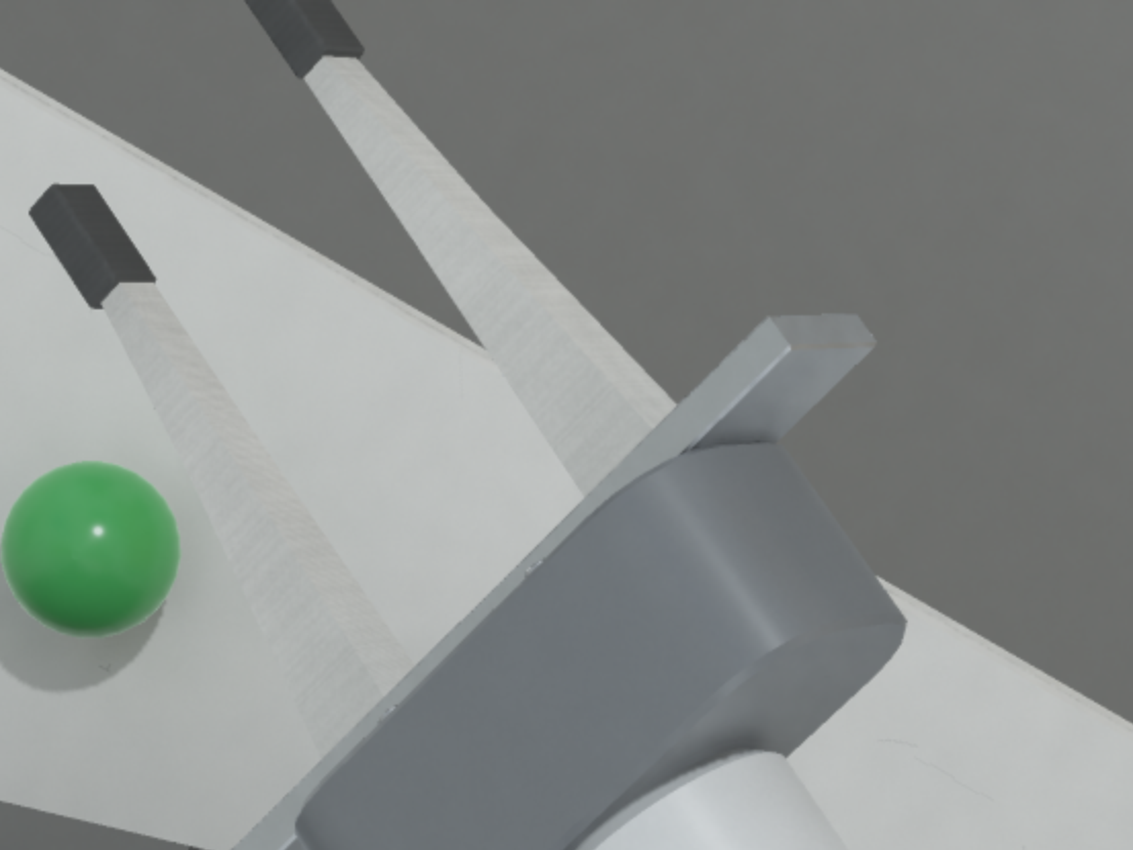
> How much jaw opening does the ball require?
3.9 cm.
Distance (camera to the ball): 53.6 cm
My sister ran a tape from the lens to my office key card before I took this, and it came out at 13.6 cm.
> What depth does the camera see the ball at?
53.6 cm.
